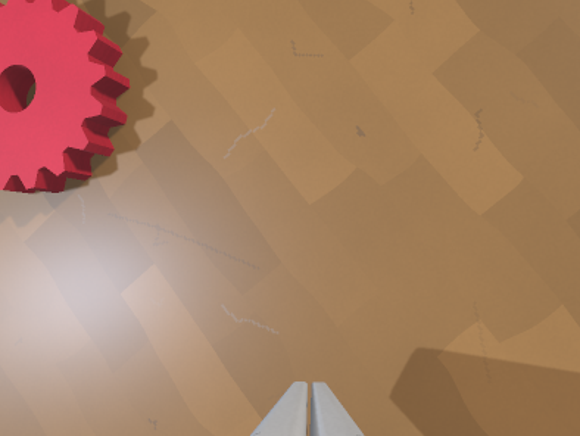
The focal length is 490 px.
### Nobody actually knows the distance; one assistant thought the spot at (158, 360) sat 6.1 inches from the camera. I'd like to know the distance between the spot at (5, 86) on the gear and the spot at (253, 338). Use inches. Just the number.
4

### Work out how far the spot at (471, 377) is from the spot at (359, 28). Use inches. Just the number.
3.6

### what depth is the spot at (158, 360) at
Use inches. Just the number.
5.5

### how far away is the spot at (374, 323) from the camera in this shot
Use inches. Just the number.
4.8

